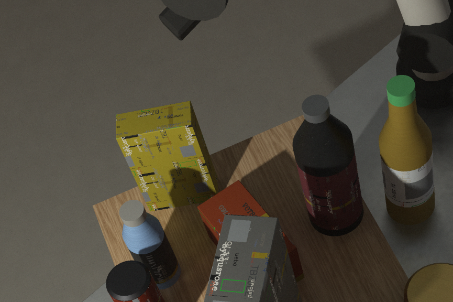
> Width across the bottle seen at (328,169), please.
0.068 m
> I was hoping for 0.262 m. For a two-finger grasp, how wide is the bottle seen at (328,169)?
0.068 m
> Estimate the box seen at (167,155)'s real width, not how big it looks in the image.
0.099 m
